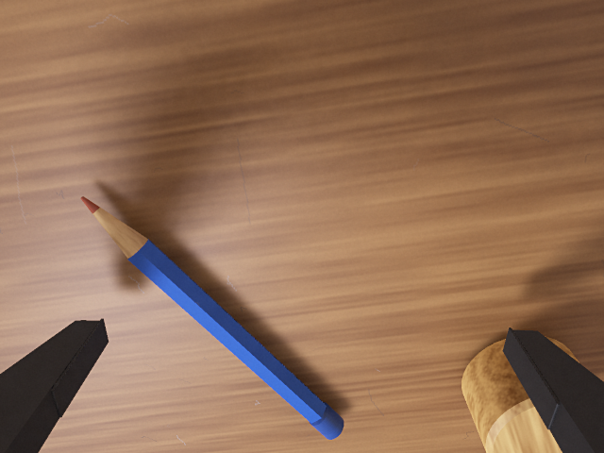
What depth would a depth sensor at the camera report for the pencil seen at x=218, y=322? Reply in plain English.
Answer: The range from the camera to the pencil seen at x=218, y=322 is 11 centimetres.
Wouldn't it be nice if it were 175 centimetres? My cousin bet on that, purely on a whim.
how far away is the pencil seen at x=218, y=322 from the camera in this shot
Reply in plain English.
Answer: The range from the camera to the pencil seen at x=218, y=322 is 11 centimetres.
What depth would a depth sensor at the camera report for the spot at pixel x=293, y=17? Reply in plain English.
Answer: Seen from the camera, the spot at pixel x=293, y=17 lies at a depth of 8 centimetres.
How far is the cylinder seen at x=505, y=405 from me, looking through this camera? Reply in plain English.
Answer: The distance from the camera to the cylinder seen at x=505, y=405 is 10 centimetres.
